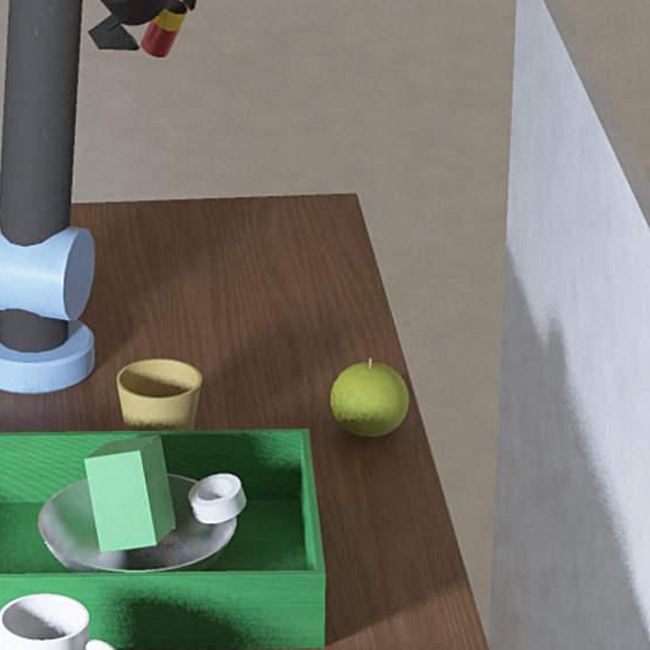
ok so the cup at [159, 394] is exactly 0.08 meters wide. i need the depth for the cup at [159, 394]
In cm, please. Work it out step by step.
Real span ≈ 8.0 cm (your figure)
Opposite edges: (119, 394), (198, 394)
Apparent span = 198 - 119 = 79 px
Focal length ≈ 3390 px
Distance = focal length × real span / apparent span = 3390 × 8.0 / 79 = 343.3 cm
